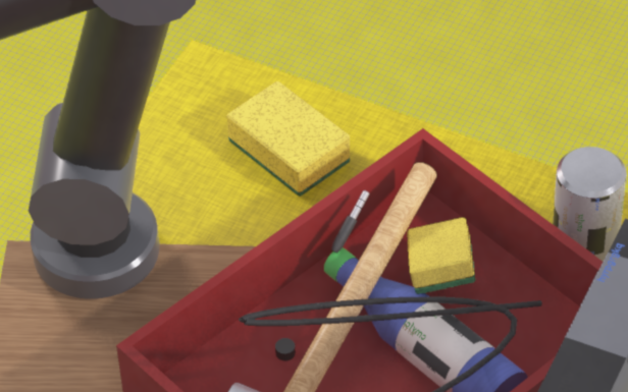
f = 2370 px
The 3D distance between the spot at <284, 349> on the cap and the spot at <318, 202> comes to 0.15 meters.
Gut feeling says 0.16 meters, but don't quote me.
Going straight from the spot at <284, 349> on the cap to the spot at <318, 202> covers 0.15 meters.
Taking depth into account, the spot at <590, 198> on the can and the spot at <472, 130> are 1.39 meters apart.
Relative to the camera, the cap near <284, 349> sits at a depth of 2.28 meters.
